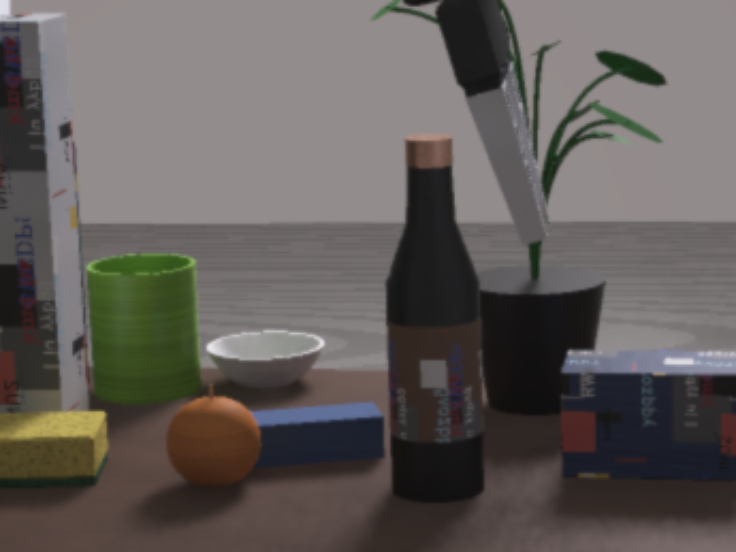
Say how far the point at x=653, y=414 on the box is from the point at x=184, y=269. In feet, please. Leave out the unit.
1.4

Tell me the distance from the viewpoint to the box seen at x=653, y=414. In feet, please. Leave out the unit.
4.8

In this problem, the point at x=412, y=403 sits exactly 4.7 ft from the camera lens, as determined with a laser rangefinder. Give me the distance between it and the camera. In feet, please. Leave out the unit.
4.7

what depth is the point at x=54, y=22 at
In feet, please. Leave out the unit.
5.1

